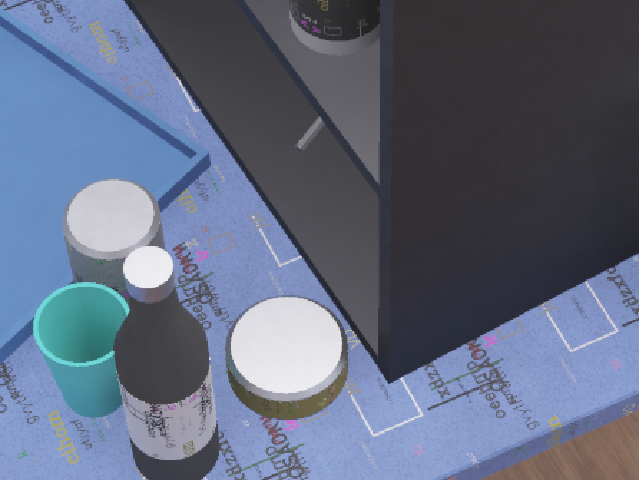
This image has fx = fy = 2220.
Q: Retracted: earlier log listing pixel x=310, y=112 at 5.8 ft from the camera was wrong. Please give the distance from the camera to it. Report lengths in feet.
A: 5.5 ft
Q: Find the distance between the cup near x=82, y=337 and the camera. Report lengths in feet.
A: 5.1 ft
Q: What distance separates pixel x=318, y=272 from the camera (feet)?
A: 5.2 ft
